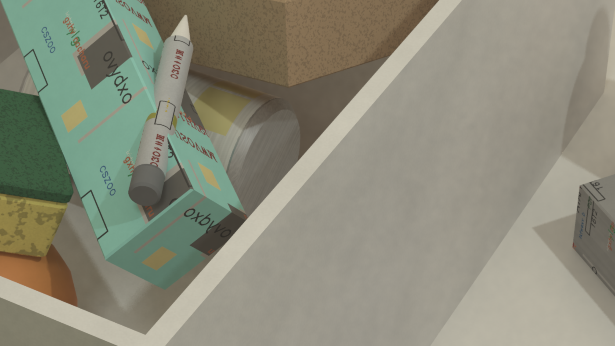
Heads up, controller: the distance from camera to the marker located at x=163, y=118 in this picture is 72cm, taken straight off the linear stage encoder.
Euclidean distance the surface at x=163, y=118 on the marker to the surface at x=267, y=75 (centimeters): 9
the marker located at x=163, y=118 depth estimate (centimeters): 72
